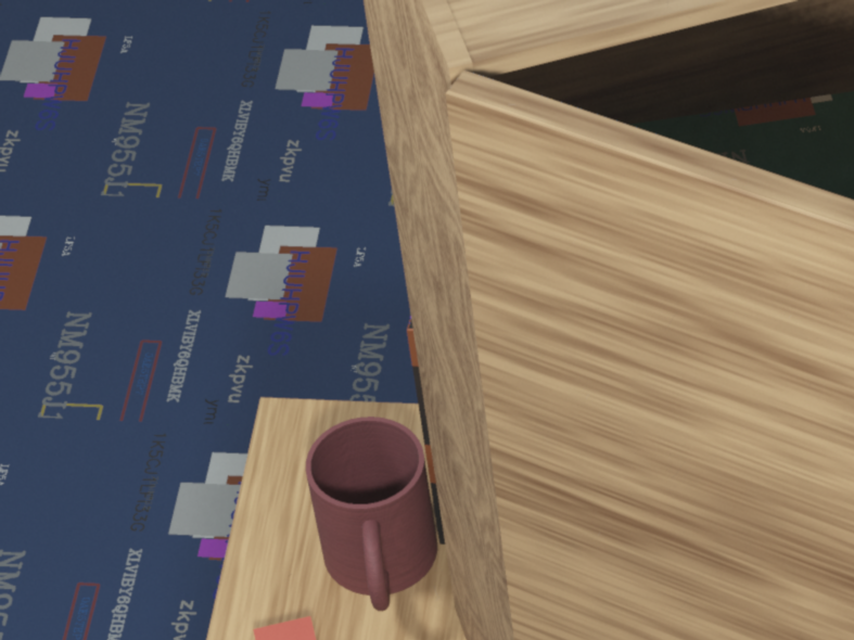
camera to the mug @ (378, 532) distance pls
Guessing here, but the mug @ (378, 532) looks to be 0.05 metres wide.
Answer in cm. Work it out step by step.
True size ≈ 6.5 cm
Edge pixels: (317, 525), (431, 502)
Size in the image = √((431 − 317)² + (525 − 502)²) = 116 px
Focal length ≈ 2920 px
Distance = focal length × true size / size in the image = 2920 × 6.5 / 116 = 163.6 cm
